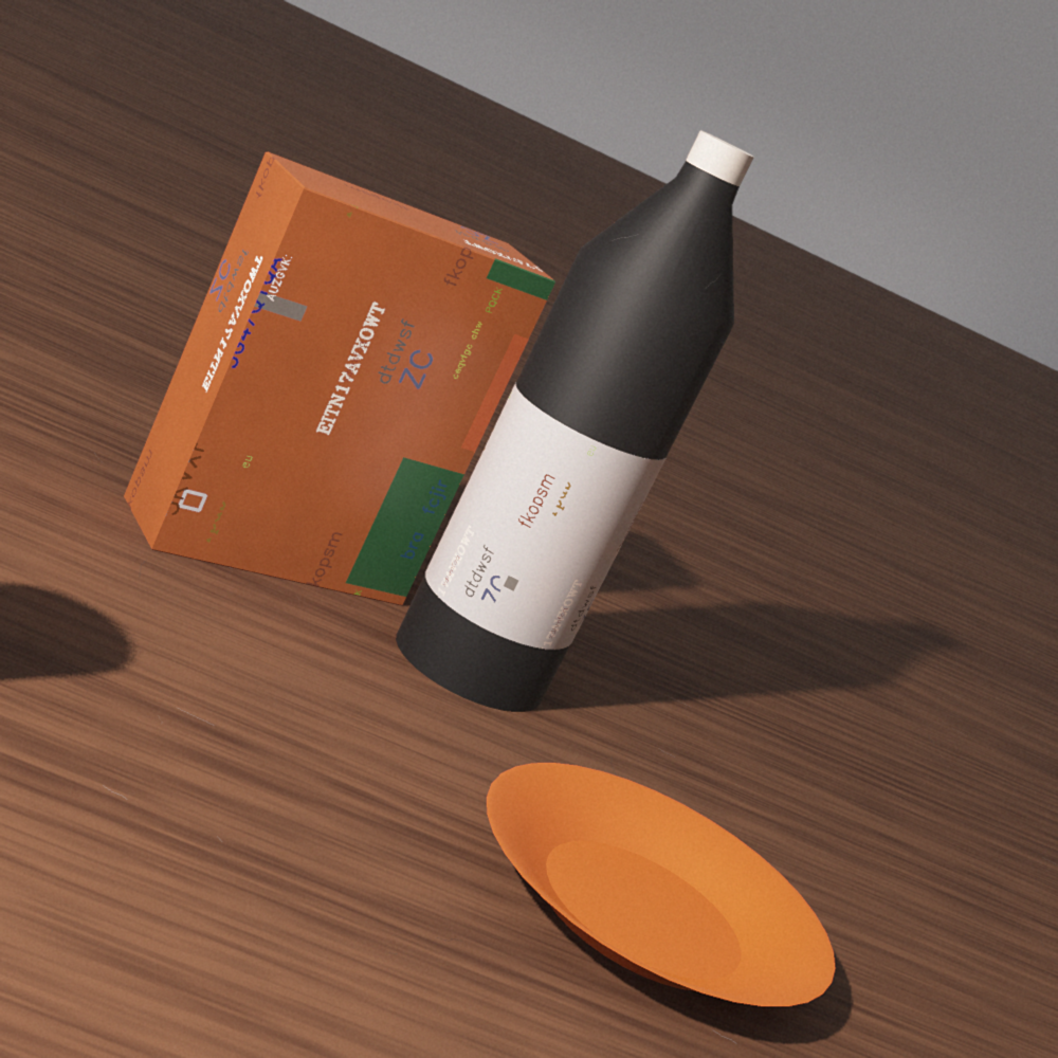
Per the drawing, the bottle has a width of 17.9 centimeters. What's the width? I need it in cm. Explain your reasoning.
True size ≈ 17.9 cm (from the question)
There's nothing to calculate: the width is 17.9 cm.
